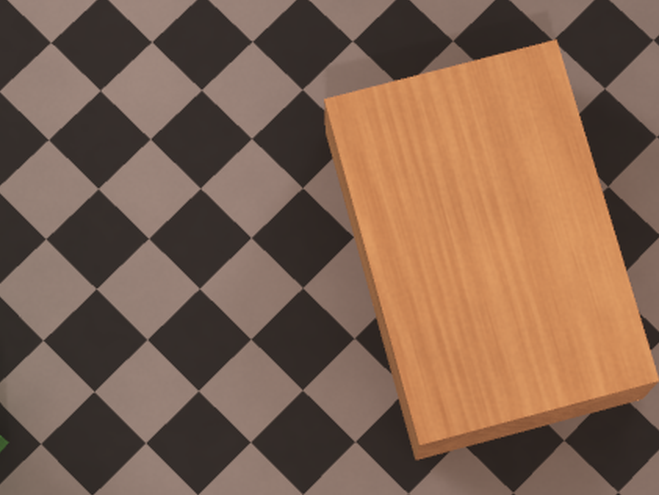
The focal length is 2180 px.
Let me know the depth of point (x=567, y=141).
About 36.8 centimeters
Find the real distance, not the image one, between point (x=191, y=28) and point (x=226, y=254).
About 4.2 centimeters
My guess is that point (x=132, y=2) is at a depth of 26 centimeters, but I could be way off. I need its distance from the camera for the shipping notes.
About 39.6 centimeters
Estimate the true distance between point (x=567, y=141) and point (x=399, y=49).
About 4.2 centimeters
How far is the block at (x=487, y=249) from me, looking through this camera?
About 36.4 centimeters
